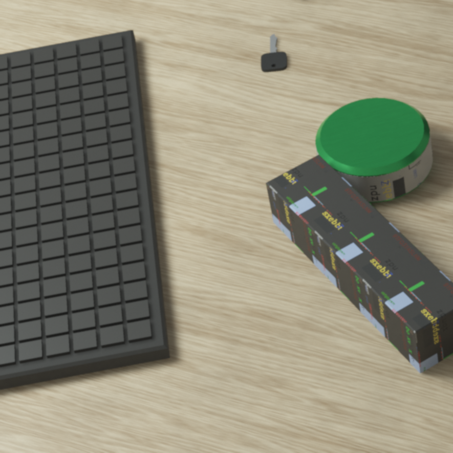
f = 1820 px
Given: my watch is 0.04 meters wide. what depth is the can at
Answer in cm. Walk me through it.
Real size ≈ 8.6 cm
Edge pixels: (340, 107), (422, 182)
Size in pixels = √((422 - 340)² + (182 - 107)²) = 111 px
Depth = focal length · real size / size in pixels = 1820 · 8.6 / 111 = 141.0 cm
